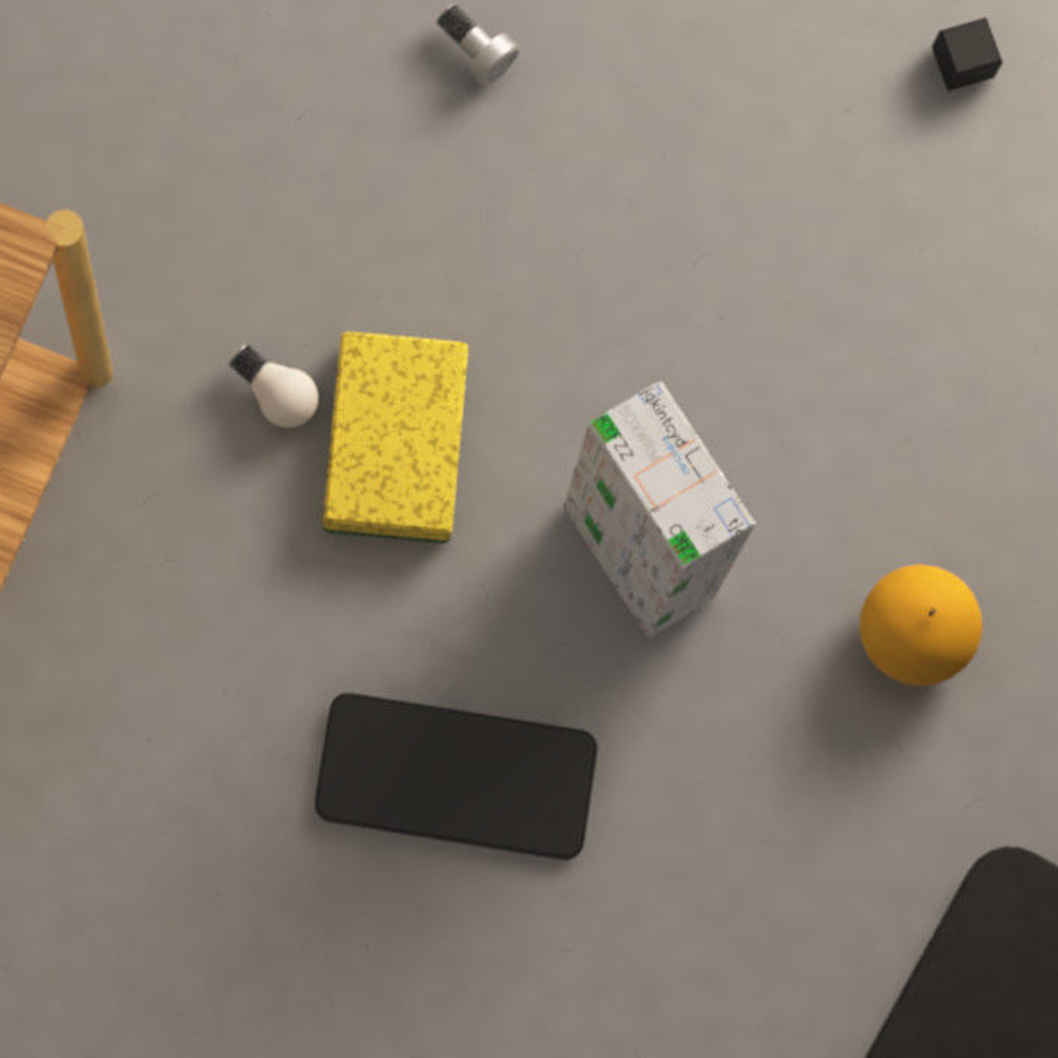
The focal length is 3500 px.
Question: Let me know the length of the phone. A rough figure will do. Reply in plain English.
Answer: I make the phone about 14cm.

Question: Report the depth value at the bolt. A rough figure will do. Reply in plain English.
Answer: I'd estimate 195cm.

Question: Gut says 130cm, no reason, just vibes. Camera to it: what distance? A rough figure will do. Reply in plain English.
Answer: I'd say 195cm.

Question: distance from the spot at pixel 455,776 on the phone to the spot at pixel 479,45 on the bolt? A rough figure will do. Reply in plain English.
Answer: The distance is about 41cm.

